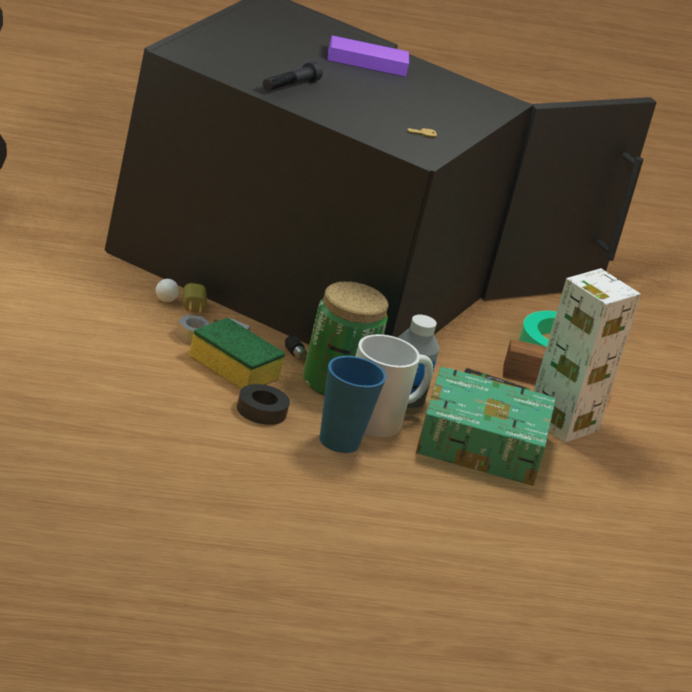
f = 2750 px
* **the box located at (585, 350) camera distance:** 11 feet
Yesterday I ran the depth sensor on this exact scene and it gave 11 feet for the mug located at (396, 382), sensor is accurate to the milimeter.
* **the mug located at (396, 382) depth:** 11 feet
